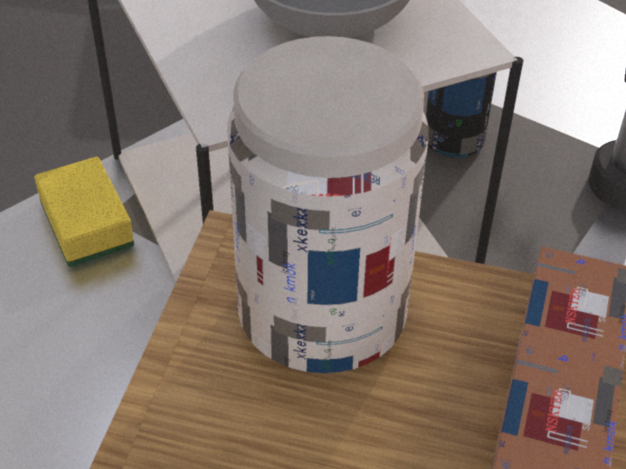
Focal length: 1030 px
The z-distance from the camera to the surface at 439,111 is 100 cm.
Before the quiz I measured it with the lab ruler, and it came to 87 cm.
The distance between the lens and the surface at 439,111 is 87 cm.
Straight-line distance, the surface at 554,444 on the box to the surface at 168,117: 186.6 cm.
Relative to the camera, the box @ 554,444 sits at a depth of 37.3 cm.
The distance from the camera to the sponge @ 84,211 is 81.1 cm.
